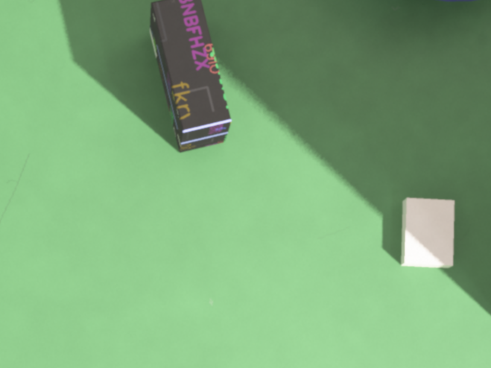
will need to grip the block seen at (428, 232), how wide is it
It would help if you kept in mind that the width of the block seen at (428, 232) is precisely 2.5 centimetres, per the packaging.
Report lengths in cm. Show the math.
Actual span ~ 2.5 cm (from the question)
No estimate is needed, so the answer is 2.5 cm.
